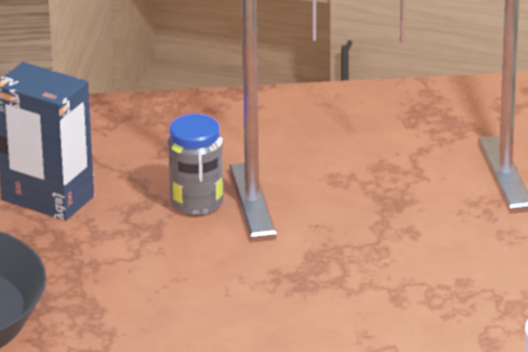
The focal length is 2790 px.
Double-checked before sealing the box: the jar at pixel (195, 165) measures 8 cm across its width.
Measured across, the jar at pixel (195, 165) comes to 8 cm.
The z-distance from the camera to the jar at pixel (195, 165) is 419 cm.
